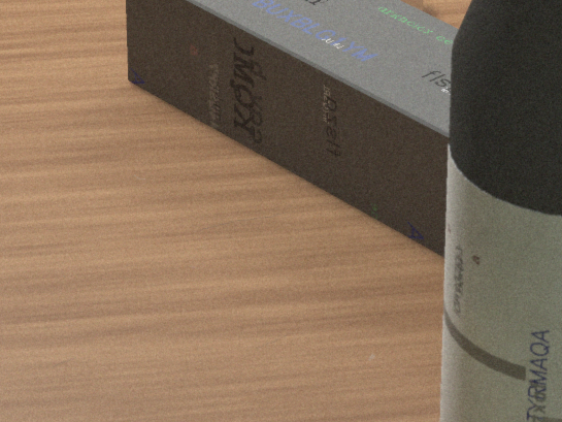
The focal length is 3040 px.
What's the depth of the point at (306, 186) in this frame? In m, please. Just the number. 0.874
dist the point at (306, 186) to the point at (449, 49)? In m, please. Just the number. 0.057
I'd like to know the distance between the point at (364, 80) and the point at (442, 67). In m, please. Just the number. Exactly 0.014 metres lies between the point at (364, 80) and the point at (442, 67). 0.014
